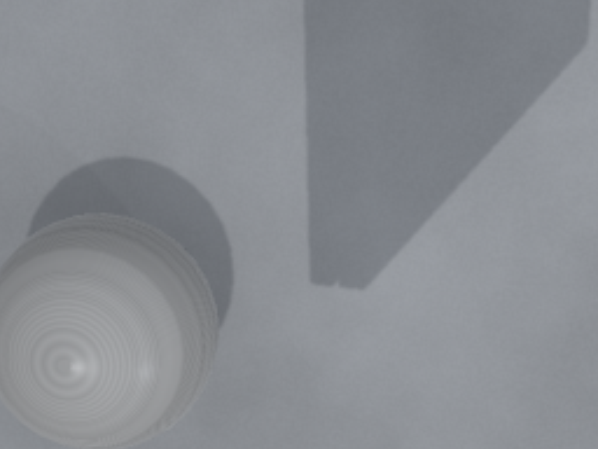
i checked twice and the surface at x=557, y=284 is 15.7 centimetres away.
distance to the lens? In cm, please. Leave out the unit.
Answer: 15.7
